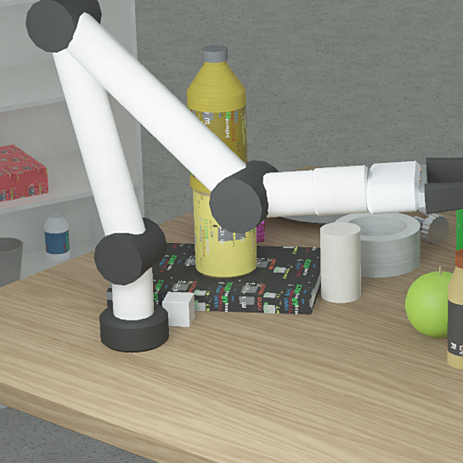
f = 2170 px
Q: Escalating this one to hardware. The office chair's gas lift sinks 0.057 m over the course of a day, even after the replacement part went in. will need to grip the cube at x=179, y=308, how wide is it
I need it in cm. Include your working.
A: Distance from the camera ≈ 252.1 cm
Opposite edges: (166, 309), (194, 309)
Size in pixels = 194 - 166 = 28 px
Real size = distance from the camera × size in pixels / focal length = 252.1 × 28 / 2170 = 3.3 cm
